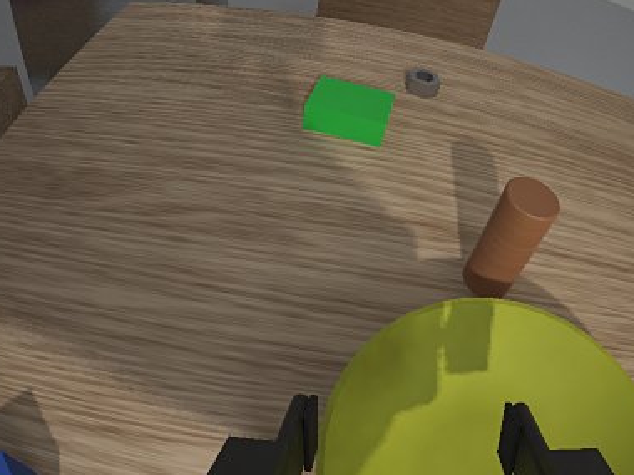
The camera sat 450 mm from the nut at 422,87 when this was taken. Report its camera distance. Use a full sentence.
The nut at 422,87 is at a depth of 450 mm.
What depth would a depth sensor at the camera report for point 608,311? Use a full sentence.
The camera is separated from point 608,311 by 312 mm.
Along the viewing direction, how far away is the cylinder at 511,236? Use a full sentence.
The range from the camera to the cylinder at 511,236 is 265 mm.
